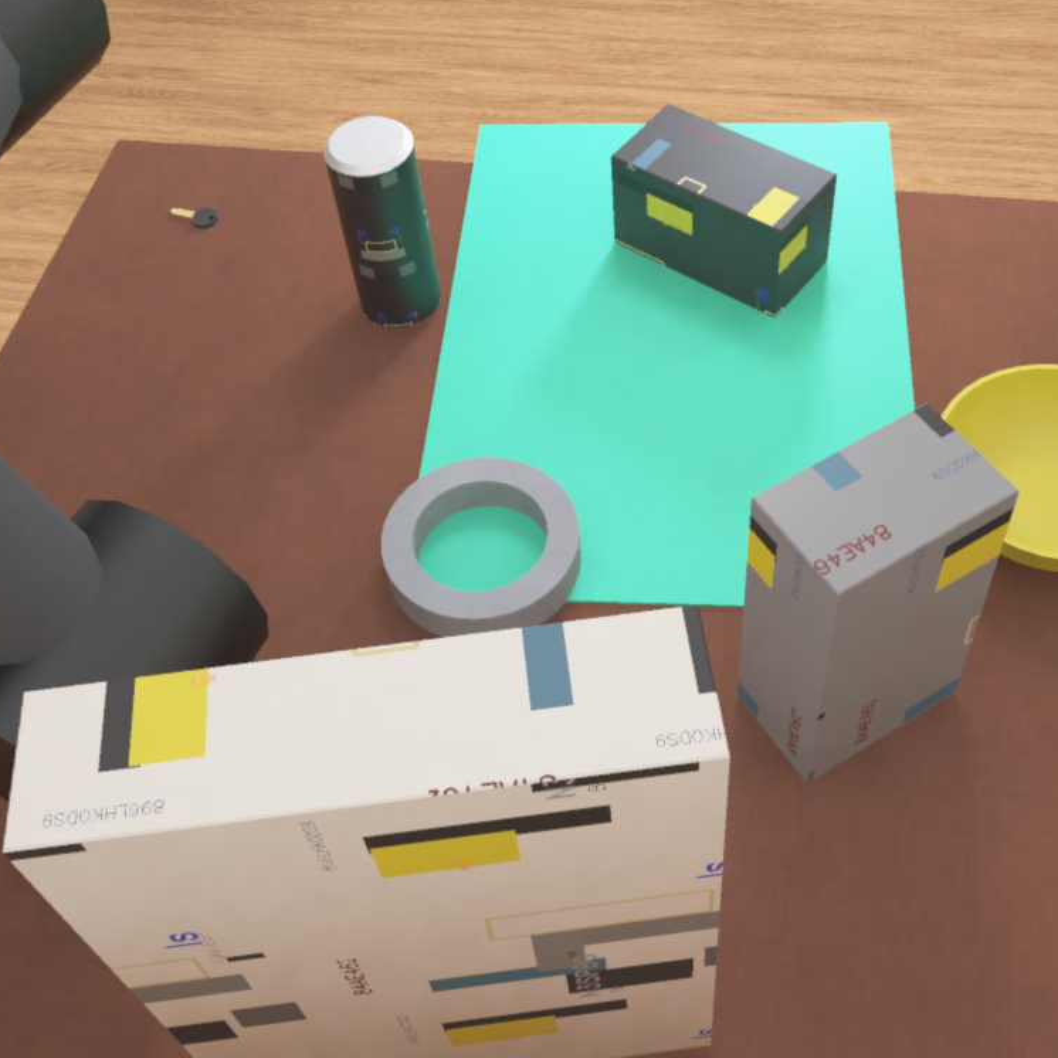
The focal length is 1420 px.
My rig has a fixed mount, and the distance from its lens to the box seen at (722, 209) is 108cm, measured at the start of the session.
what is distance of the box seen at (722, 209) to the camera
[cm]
108

